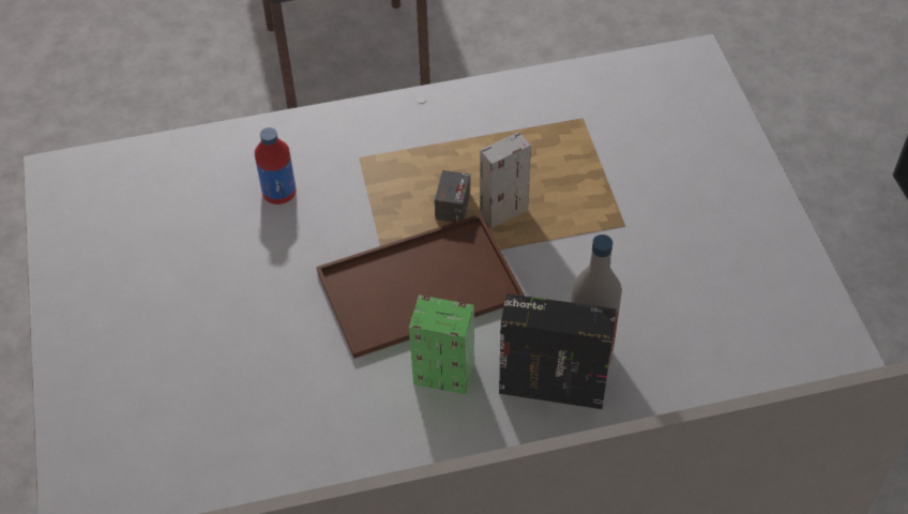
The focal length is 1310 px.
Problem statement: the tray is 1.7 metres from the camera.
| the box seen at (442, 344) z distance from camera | 1.5 metres |
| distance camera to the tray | 1.7 metres |
